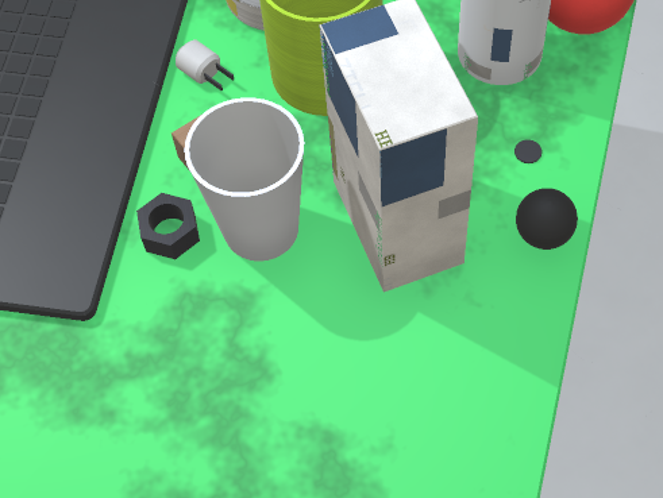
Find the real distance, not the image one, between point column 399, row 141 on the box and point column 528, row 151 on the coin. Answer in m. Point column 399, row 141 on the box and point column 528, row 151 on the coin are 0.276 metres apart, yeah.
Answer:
0.276
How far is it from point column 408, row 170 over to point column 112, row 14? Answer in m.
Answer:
0.429
